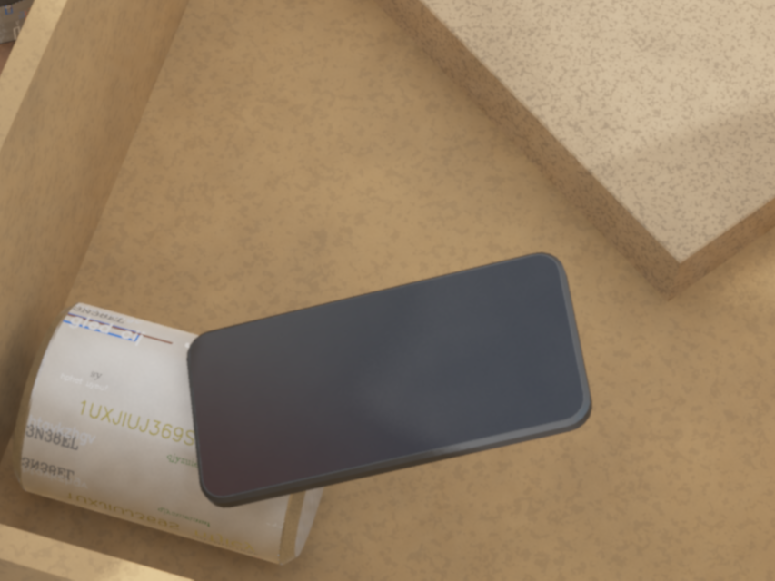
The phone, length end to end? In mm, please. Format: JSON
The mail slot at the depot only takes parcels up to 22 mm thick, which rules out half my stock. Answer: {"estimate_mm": 141}
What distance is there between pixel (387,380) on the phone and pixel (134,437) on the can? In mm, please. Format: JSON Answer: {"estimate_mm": 96}
